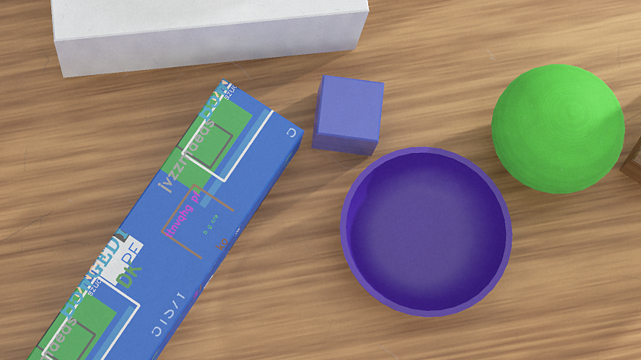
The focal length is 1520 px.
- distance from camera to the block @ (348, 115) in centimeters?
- approximately 75.3 cm
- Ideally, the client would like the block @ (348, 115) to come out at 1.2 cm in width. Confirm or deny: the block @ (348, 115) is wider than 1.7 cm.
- yes
